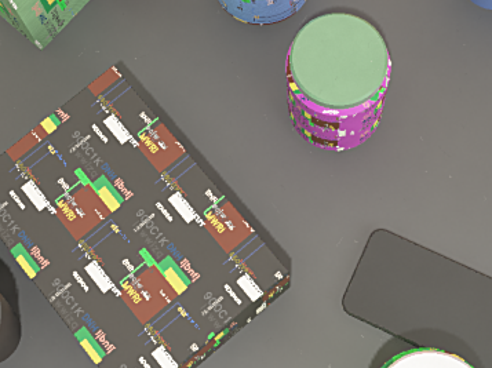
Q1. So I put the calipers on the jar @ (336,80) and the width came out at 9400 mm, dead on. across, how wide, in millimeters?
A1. I think there's been a mix-up: it looks like 77 mm, not 9400 mm.

